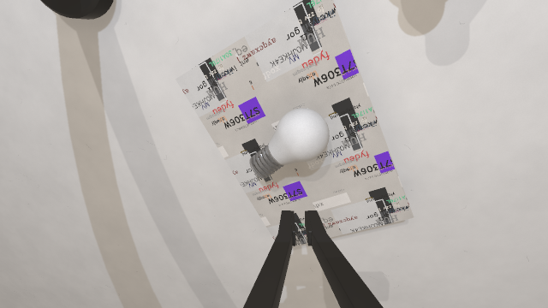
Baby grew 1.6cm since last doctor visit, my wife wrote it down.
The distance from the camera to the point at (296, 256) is 34.9cm.
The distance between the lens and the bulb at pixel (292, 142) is 20cm.
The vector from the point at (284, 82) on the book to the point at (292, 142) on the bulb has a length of 6.3cm.
